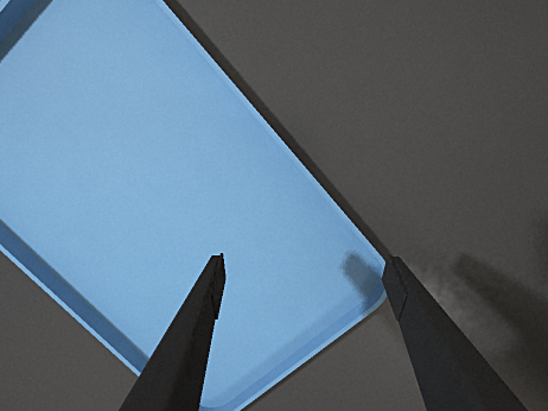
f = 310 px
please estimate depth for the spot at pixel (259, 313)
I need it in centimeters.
21.4 centimetres.
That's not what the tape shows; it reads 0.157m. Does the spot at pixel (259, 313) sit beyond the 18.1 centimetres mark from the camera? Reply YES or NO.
NO.
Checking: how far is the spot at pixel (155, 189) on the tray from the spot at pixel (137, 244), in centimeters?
2.9 centimetres.
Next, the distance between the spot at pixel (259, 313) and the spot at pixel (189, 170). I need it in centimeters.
7.8 centimetres.
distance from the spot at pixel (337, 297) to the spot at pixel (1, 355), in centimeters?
18.3 centimetres.
